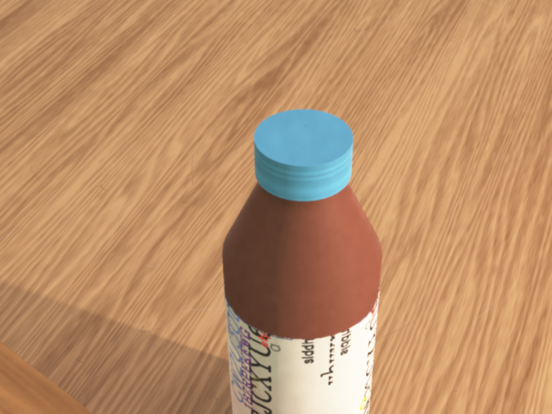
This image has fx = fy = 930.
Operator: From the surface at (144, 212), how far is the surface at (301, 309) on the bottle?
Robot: 8.6 in.
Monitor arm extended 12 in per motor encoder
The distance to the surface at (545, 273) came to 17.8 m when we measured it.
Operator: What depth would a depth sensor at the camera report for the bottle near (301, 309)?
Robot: 11.4 in.
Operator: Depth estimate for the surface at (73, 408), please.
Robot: 11.7 in.
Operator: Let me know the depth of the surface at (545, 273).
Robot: Roughly 17.8 in. The 17.8 m figure must have the wrong number or unit.
